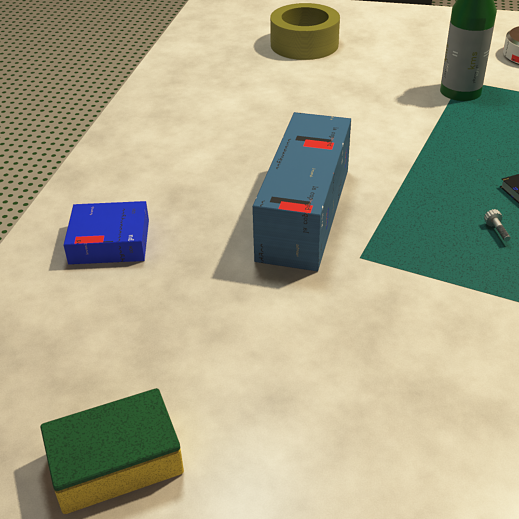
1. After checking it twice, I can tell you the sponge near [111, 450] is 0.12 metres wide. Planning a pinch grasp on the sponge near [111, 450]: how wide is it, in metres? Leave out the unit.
0.12
